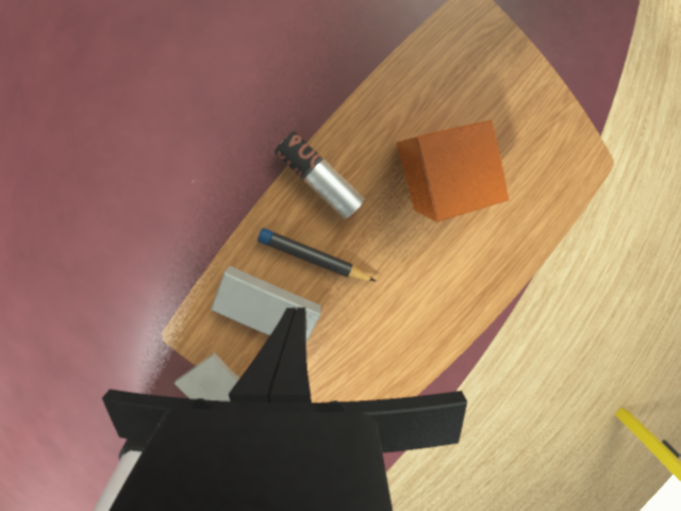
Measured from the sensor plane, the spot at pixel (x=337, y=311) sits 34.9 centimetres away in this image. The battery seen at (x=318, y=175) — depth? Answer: approx. 28.5 centimetres
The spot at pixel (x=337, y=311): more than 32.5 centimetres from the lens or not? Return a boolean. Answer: true
